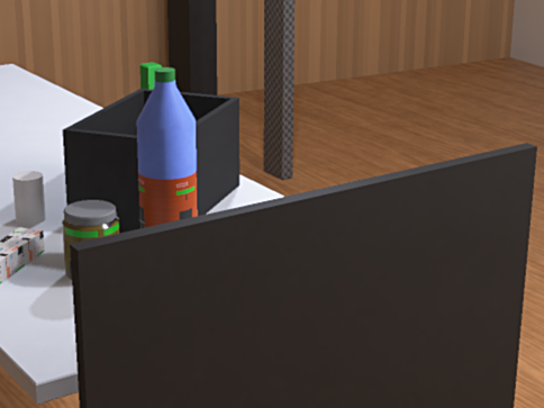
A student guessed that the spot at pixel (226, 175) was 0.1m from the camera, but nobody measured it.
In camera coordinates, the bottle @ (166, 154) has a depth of 1.68m.
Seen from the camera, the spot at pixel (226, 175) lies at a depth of 2.08m.
